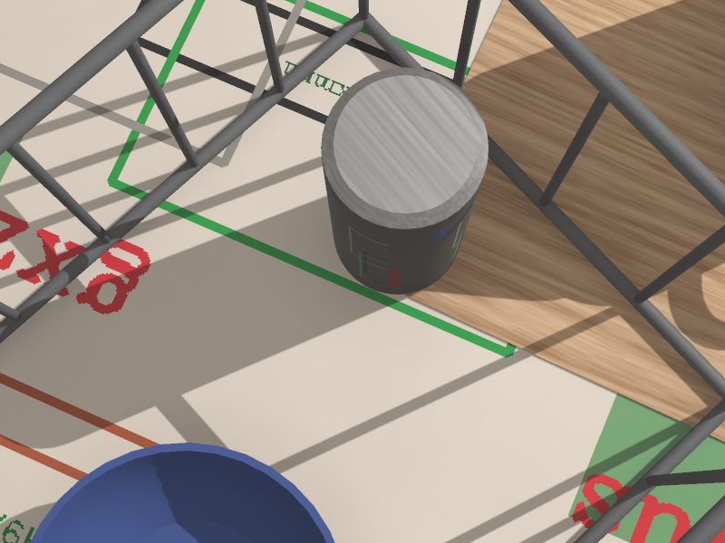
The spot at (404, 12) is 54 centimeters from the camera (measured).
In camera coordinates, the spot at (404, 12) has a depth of 54 centimeters.
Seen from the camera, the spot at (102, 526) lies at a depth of 48.4 centimeters.
